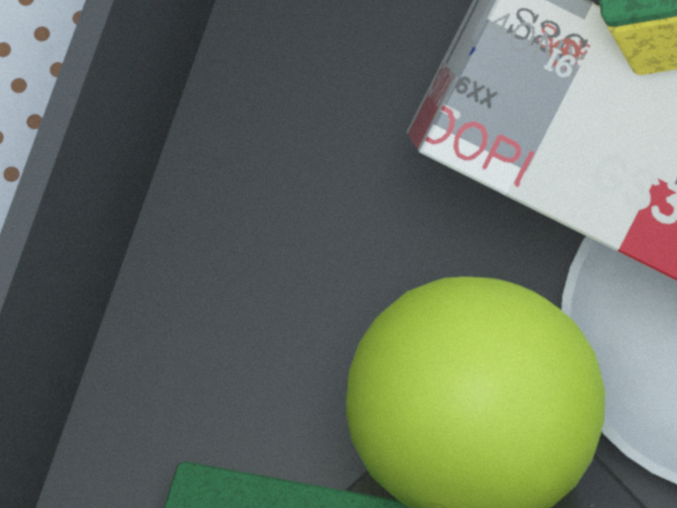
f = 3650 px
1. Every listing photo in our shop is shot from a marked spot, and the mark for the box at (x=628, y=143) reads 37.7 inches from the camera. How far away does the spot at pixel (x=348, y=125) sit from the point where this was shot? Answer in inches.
41.7 inches from the camera.
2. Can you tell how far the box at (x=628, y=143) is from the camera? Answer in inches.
The stated value is 37.7 inches.
